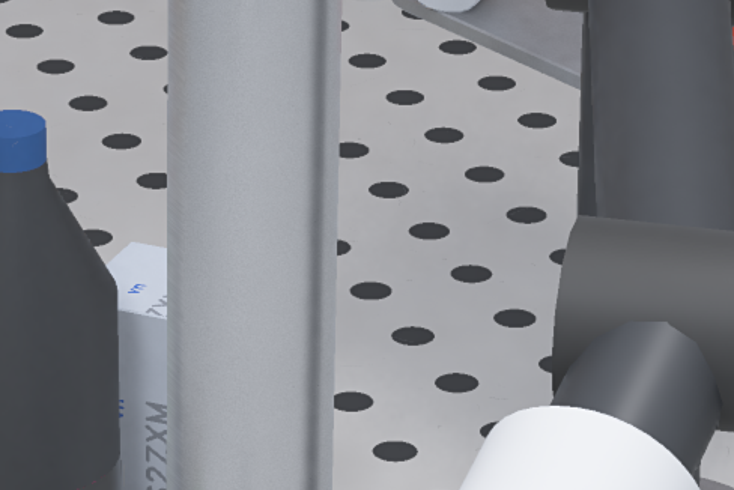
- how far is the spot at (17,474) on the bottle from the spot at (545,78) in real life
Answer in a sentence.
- A string stretched from the spot at (17,474) on the bottle to the spot at (545,78) would measure 2.9 ft.
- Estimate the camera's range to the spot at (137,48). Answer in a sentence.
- Relative to the camera, the spot at (137,48) sits at a depth of 9.4 ft.
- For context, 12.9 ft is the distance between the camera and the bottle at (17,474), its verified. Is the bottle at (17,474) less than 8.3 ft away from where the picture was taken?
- No
